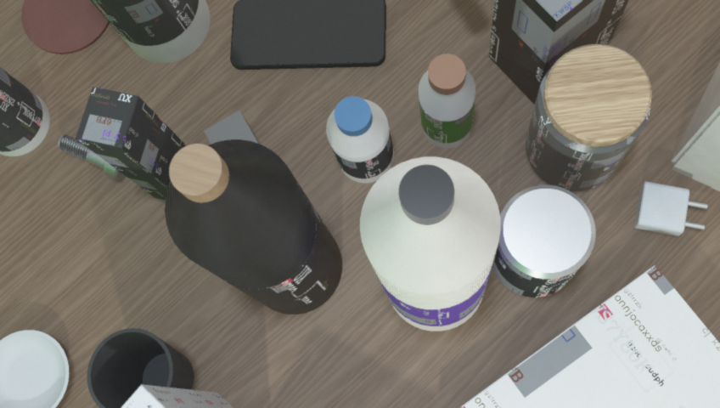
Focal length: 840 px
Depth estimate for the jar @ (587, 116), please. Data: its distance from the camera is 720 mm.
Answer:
Depth: 720 mm.
